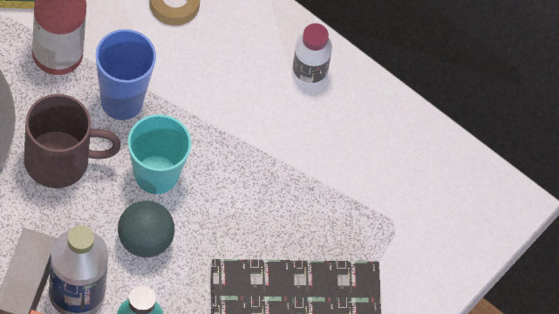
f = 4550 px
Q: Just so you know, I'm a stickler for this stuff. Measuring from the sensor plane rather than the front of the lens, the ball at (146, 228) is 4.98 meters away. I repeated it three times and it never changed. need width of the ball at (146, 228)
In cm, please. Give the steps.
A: Distance from the camera ~ 498.0 cm (given)
Edges: (118, 229), (173, 229)
Apparent size = 173 - 118 = 55 px
Actual size = distance from the camera * apparent size / focal length = 498.0 * 55 / 4550 = 6.0 cm
